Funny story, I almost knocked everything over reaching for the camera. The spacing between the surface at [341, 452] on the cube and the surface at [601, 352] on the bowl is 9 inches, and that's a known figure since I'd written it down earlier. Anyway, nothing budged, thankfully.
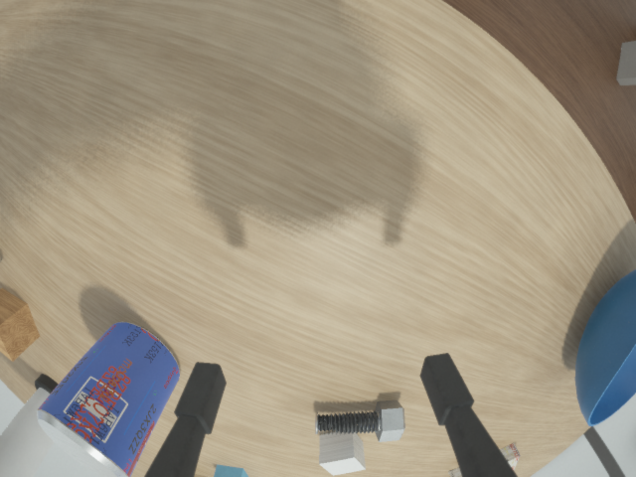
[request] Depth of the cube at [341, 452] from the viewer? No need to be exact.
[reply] 7 inches
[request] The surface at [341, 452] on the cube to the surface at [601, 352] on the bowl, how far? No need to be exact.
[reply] 9 inches
